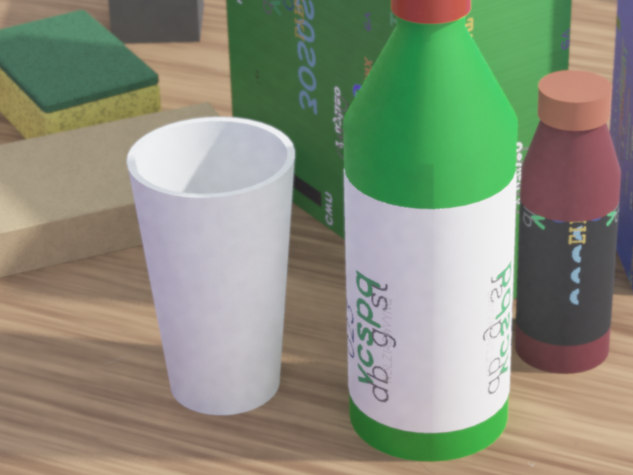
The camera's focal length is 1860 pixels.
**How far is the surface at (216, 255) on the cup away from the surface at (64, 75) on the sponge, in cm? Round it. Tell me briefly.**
About 29 cm.

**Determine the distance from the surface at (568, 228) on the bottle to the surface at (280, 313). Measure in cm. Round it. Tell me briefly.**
It's about 13 cm.

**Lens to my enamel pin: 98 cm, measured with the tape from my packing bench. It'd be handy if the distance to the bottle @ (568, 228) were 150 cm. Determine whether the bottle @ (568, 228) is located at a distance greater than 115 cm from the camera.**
No

